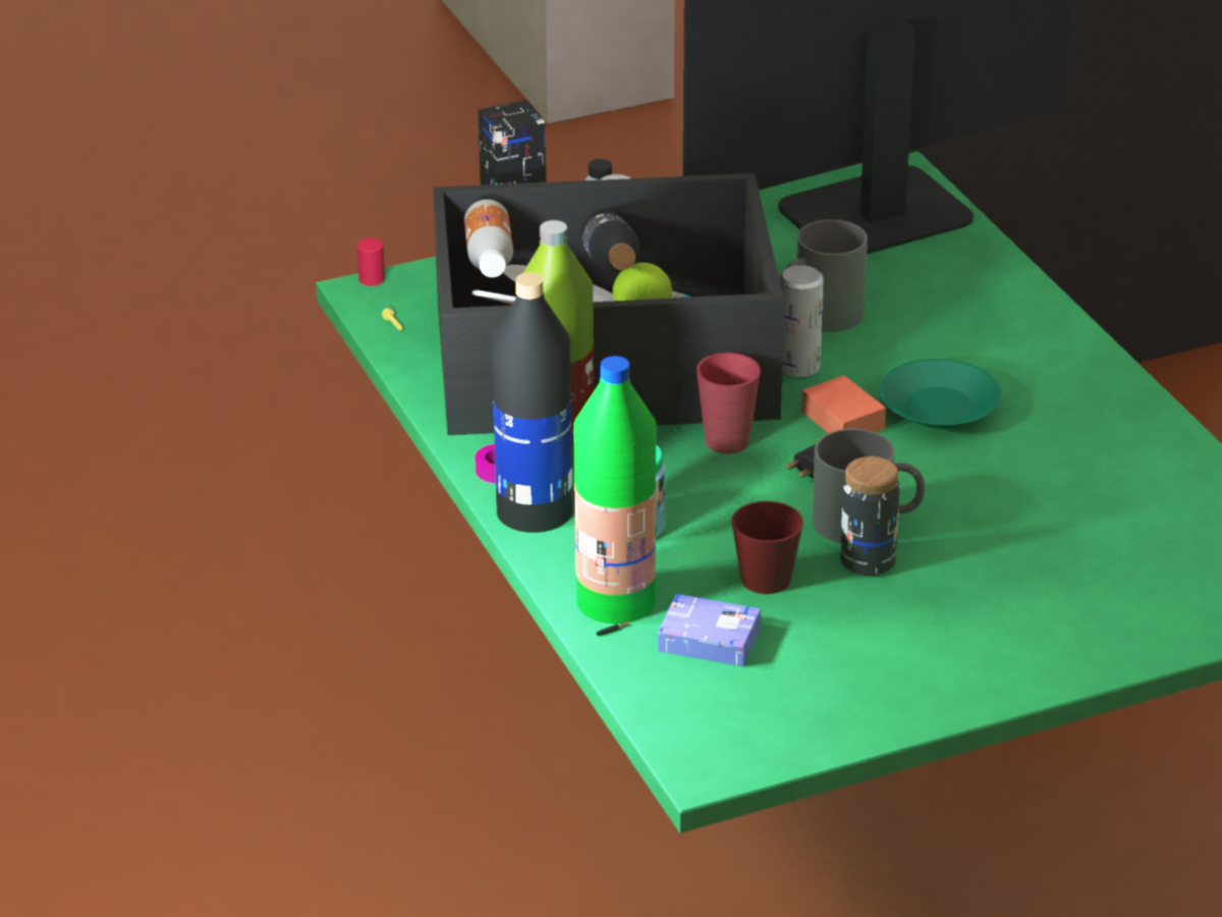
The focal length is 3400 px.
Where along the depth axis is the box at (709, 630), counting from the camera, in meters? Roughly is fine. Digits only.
3.7
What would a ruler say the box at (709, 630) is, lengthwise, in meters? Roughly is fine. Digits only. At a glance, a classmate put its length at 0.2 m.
0.1
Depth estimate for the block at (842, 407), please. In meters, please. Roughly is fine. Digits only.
4
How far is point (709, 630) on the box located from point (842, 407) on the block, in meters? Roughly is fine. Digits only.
0.5
